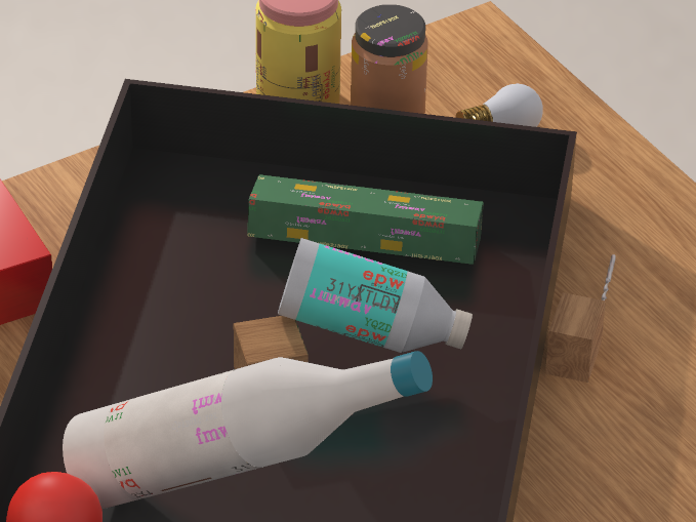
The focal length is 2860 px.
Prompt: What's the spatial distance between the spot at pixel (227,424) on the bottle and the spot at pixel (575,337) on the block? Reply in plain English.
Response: They're about 0.35 m apart.

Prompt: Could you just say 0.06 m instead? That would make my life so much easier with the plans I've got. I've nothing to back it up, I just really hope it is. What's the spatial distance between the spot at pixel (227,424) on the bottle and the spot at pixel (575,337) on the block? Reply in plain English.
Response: Roughly 0.35 m.

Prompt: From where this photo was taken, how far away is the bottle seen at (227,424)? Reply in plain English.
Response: Estimated at 2.11 m.

